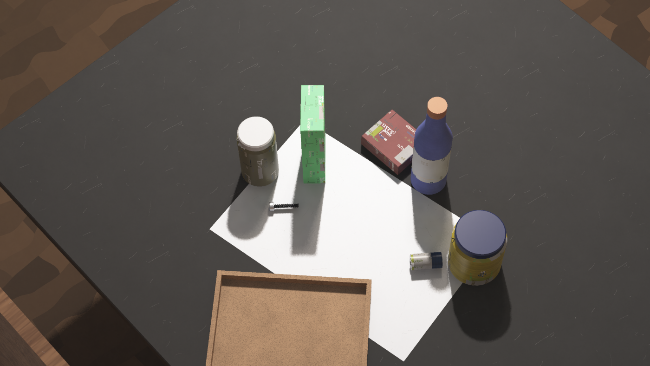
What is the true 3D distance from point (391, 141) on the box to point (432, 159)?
~14 cm.

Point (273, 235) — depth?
~203 cm.

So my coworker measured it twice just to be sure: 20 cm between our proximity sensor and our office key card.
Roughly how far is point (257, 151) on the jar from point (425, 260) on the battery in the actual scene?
~32 cm.

